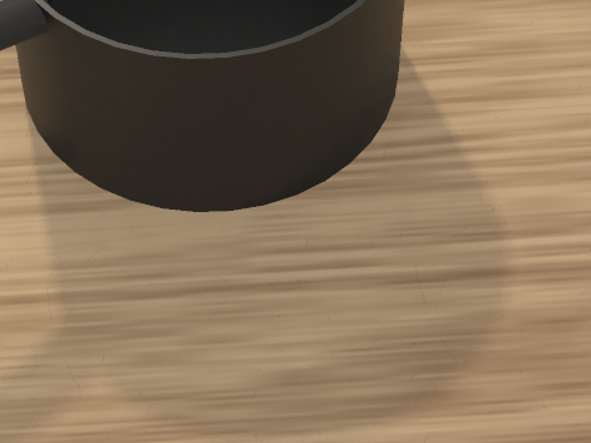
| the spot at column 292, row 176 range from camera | 1.3 meters. |
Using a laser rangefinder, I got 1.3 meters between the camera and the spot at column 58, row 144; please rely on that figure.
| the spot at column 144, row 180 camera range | 1.3 meters. |
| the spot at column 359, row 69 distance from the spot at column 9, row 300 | 0.2 meters. |
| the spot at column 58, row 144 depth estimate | 1.3 meters. |
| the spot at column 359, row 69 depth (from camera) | 1.3 meters. |
